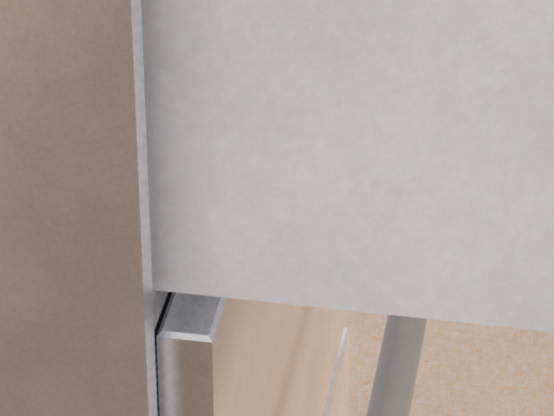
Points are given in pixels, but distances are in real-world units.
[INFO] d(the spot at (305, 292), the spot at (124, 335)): 3.8 cm.
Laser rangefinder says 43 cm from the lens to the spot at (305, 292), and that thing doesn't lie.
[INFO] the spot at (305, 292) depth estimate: 43 cm.
